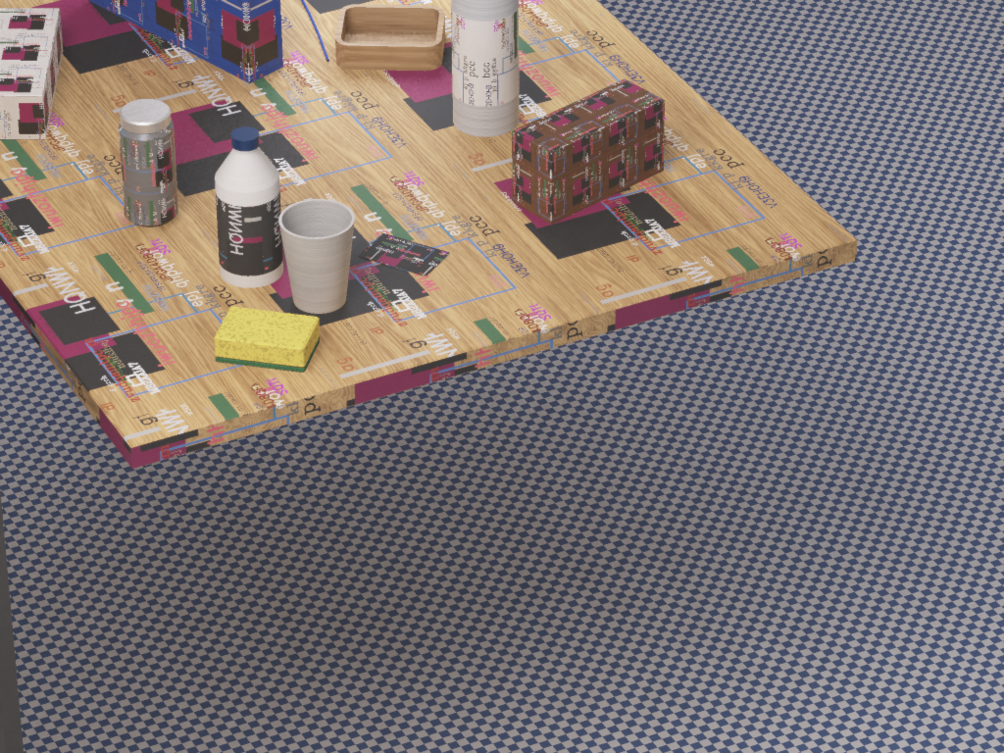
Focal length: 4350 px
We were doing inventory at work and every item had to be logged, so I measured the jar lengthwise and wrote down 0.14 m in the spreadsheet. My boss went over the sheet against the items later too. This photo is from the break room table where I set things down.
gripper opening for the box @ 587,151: 0.11 m
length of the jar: 0.14 m
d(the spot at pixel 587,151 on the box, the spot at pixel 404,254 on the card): 0.23 m
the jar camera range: 4.68 m
